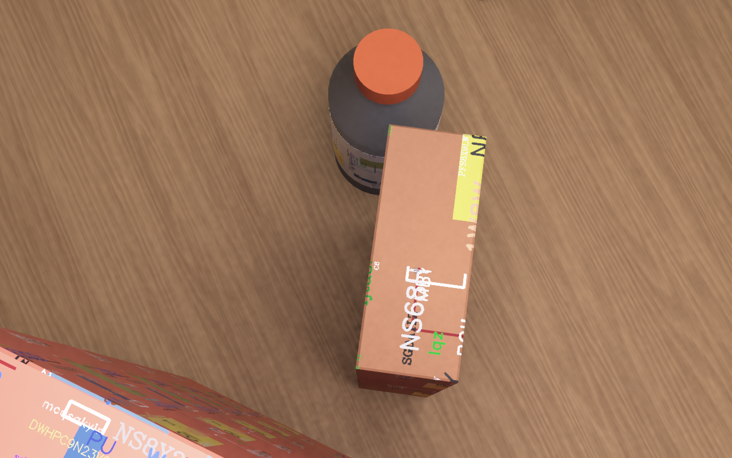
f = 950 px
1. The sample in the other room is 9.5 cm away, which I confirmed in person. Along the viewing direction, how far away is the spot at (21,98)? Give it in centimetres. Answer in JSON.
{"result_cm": 54}
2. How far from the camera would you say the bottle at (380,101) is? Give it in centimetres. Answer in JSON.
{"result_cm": 41.4}
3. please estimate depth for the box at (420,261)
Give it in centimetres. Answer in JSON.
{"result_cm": 34.2}
